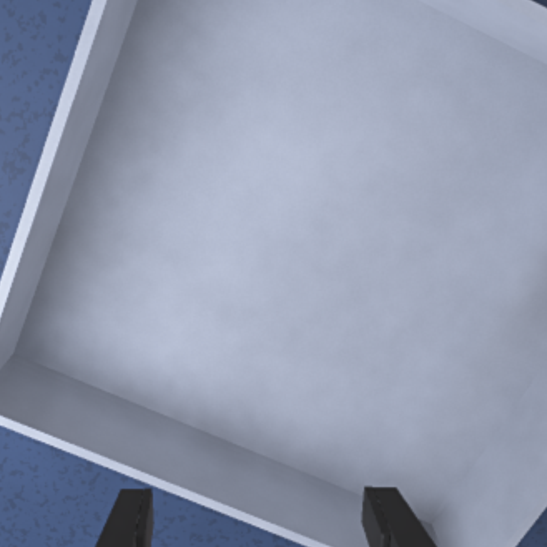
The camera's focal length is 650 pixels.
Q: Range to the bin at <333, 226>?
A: 27.8 centimeters
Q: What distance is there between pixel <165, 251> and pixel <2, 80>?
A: 9.4 centimeters
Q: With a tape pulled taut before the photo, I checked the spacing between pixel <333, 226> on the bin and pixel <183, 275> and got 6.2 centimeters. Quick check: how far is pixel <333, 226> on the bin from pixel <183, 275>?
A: 6.2 centimeters
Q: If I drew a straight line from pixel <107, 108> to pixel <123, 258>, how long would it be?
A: 5.7 centimeters
